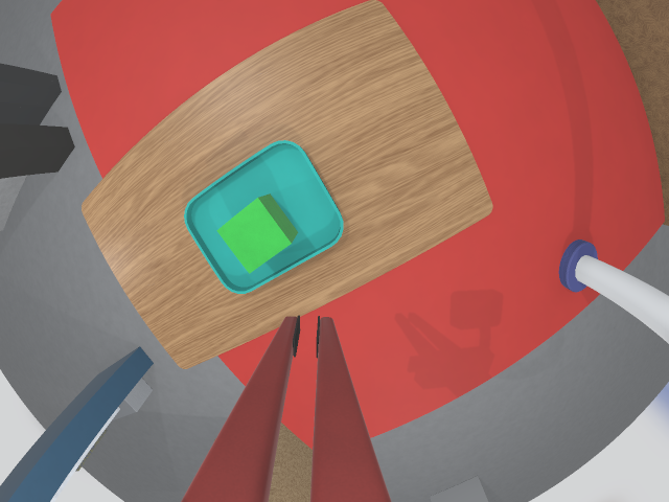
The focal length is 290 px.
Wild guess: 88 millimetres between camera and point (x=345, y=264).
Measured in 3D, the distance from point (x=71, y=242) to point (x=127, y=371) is 796 millimetres.
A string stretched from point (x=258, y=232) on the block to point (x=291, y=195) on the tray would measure 74 millimetres.
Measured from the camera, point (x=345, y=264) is 368 millimetres away.
